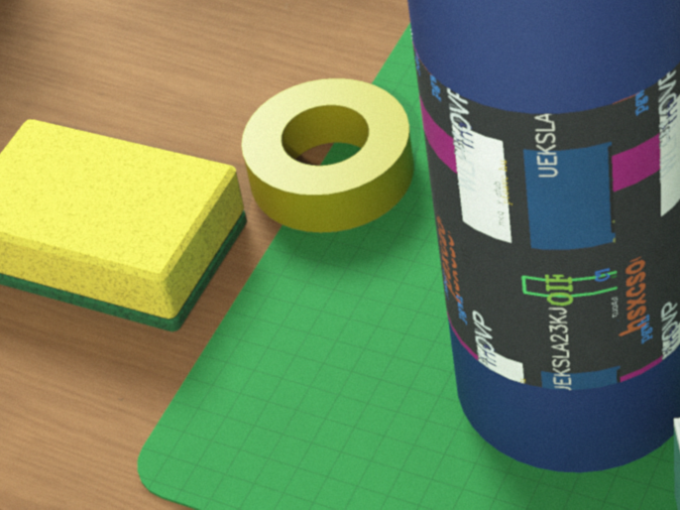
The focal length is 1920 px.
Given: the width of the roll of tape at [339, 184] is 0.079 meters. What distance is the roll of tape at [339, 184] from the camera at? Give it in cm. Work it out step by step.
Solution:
Physical span = 7.9 cm, as given
Edges: (246, 169), (411, 141)
Span in pixels = √((411 - 246)² + (169 - 141)²) = 167 px
Depth = focal length × physical span / span in pixels = 1920 × 7.9 / 167 = 90.8 cm
